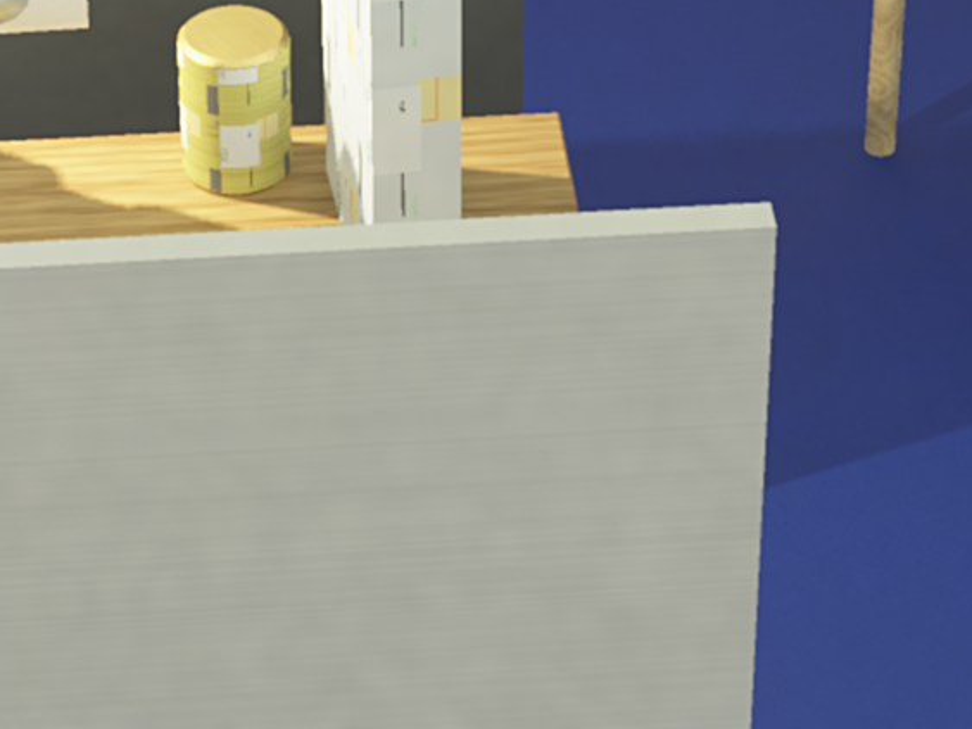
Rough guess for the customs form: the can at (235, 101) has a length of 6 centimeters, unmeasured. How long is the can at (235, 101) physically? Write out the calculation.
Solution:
Depth ~ 295.1 cm
Endpoints: (232, 7), (237, 193)
Span in the image = sqrt((237 - 232)**2 + (193 - 7)**2) = 186 px
Focal length ~ 4380 px
True span = depth * span in the image / focal length = 295.1 * 186 / 4380 = 12.5 cm
